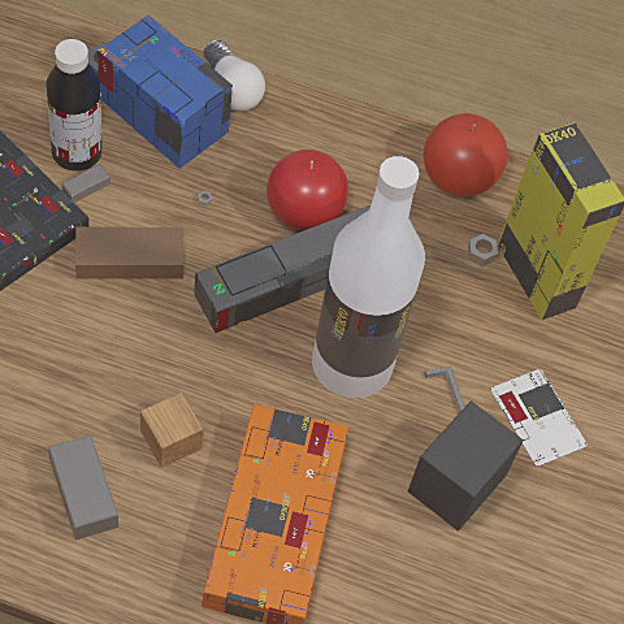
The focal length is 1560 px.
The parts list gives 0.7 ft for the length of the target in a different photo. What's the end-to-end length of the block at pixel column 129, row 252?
About 0.3 ft
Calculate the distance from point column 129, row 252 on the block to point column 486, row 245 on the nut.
About 1.1 ft
